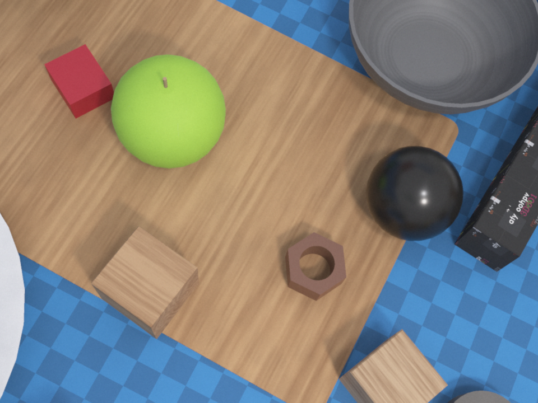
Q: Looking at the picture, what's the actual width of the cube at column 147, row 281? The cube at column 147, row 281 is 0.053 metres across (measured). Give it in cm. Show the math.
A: Physical size = 5.3 cm, as given
There's nothing to calculate: the width is 5.3 cm.
